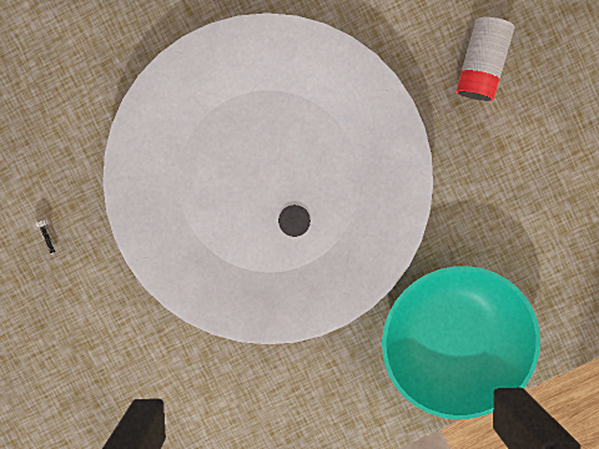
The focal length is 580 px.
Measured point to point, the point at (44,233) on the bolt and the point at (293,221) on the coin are 7.1 inches apart.
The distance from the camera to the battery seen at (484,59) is 15.1 inches.
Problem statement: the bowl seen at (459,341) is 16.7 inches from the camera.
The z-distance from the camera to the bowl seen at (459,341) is 16.7 inches.
